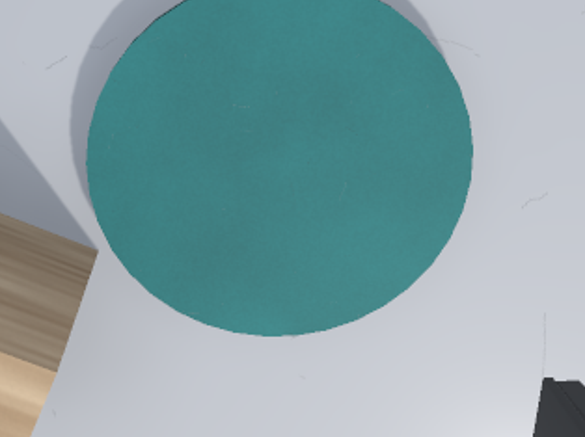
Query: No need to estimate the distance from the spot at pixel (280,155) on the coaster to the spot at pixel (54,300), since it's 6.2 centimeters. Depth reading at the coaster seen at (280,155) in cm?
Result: 18.1 cm.
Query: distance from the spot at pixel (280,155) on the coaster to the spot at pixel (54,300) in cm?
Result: 6.2 cm.
